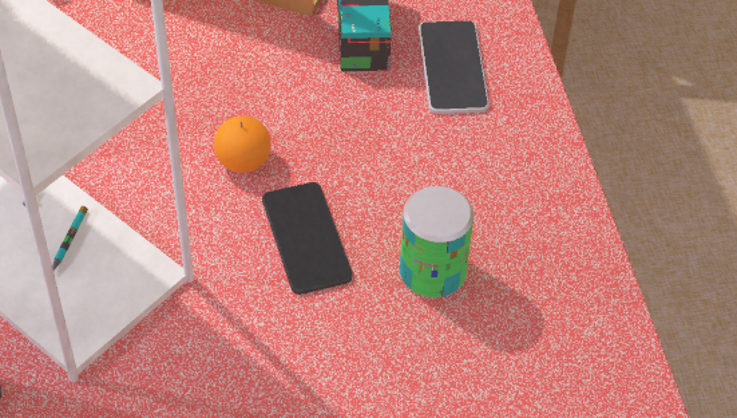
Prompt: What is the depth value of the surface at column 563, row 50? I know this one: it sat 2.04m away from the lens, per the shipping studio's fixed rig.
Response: No need to estimate: it's 2.04m.

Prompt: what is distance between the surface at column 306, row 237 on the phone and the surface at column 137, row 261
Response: Straight line: 0.15m.

